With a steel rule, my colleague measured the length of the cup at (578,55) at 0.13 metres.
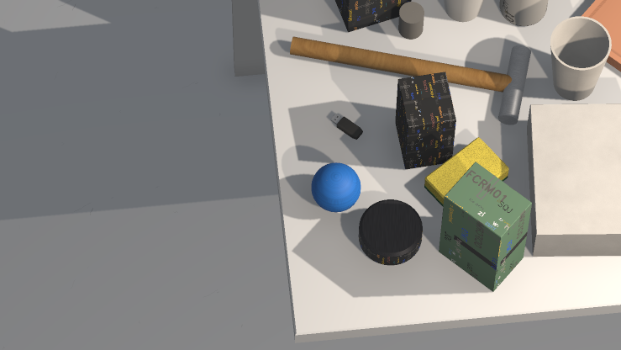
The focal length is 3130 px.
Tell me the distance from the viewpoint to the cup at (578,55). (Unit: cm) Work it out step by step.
Actual span: about 13.0 cm (your figure)
Edges: (581, 16), (581, 99)
Apparent span = 99 - 16 = 83 px
Distance from the camera = focal length * actual span / apparent span = 3130 * 13.0 / 83 = 490.2 cm
